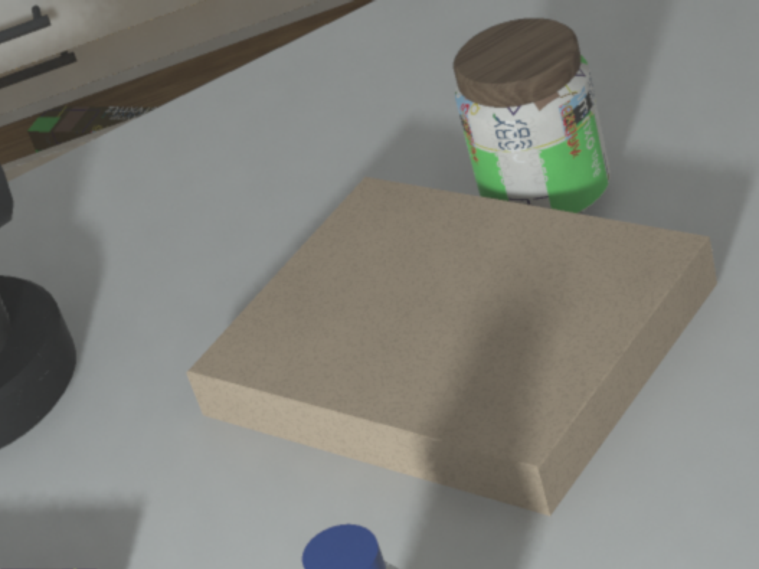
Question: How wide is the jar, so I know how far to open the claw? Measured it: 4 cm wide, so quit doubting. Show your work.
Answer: Actual size = 4.0 cm (from the question)
There's nothing to calculate: the width is 4.0 cm.
